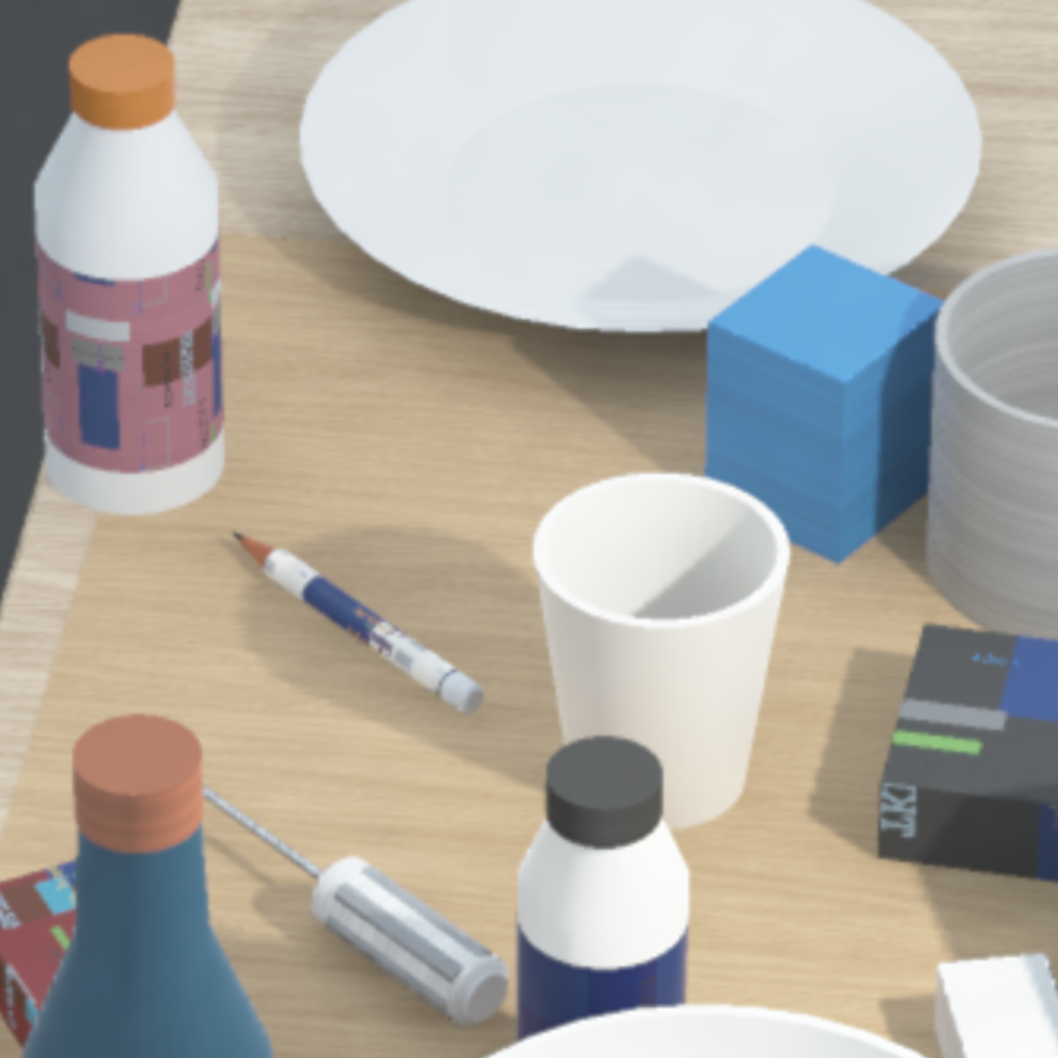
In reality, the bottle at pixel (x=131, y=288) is 0.05 m wide.
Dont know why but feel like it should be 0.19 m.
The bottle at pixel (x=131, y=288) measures 0.05 m across.
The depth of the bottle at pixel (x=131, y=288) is 2.16 m.
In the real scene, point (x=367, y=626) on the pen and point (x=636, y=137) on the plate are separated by 0.27 m, point to point.
